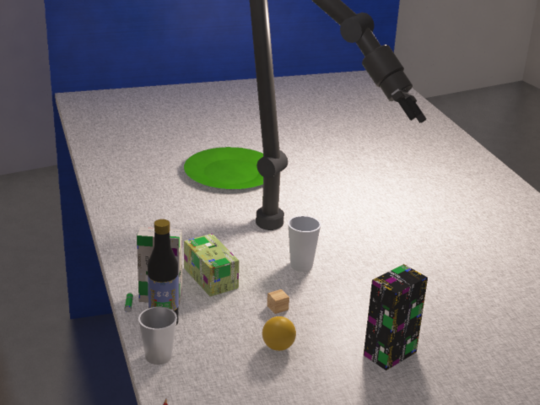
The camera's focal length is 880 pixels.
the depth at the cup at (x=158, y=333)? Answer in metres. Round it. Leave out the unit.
1.6
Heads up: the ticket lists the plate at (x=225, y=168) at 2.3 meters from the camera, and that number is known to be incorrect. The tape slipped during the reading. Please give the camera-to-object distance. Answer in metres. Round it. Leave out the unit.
2.4
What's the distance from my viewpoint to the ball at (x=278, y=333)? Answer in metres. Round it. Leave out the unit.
1.7
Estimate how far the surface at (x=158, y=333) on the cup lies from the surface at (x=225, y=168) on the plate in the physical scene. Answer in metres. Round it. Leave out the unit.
0.9
